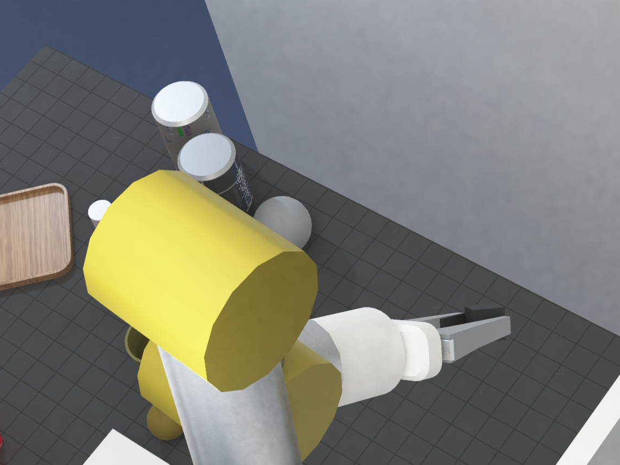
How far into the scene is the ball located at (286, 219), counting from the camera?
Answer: 186.8cm
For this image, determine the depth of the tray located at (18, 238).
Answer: 200.1cm
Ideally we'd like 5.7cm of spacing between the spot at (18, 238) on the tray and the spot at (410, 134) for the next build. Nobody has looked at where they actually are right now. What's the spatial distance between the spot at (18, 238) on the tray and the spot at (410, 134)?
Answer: 61cm
